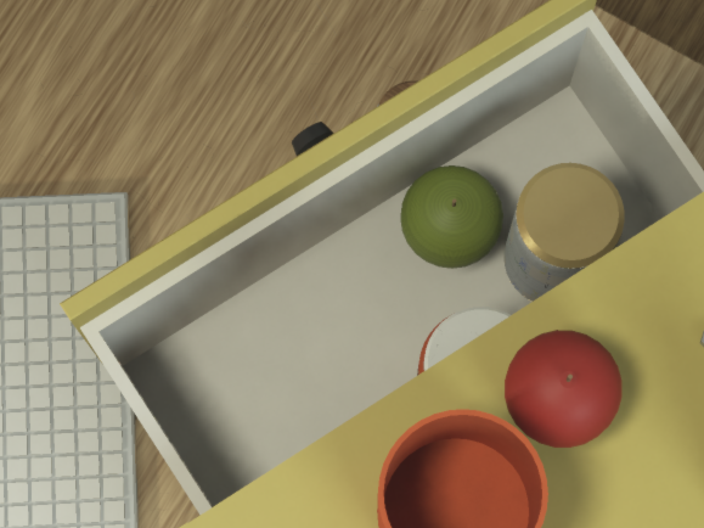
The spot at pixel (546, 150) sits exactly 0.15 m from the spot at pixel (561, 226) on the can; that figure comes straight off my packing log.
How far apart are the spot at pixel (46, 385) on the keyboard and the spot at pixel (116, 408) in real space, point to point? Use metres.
0.06 m
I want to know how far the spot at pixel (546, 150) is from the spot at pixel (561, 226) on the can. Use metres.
0.15 m
